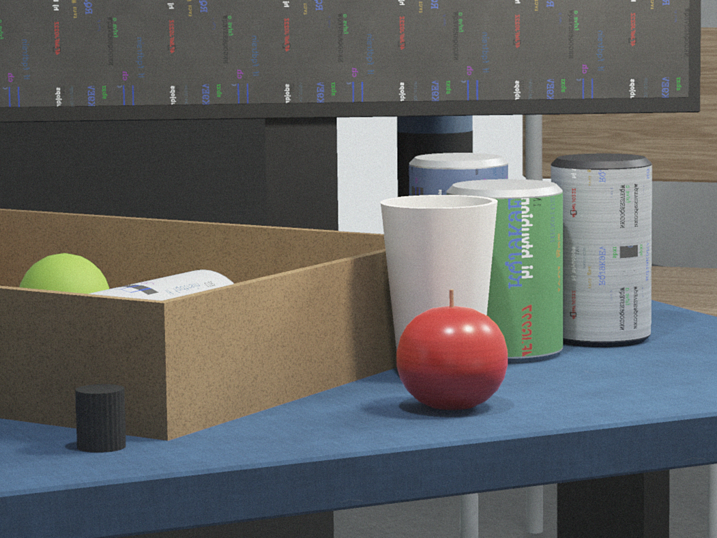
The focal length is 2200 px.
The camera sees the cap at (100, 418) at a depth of 115.2 centimetres.
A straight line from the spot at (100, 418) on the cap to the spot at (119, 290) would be 12.4 centimetres long.
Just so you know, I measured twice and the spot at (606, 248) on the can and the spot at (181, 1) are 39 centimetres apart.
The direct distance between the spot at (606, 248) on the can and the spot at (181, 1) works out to 39 centimetres.
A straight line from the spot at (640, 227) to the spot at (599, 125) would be 204 centimetres long.
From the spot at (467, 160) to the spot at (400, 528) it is 221.5 centimetres.
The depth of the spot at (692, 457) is 114.9 centimetres.
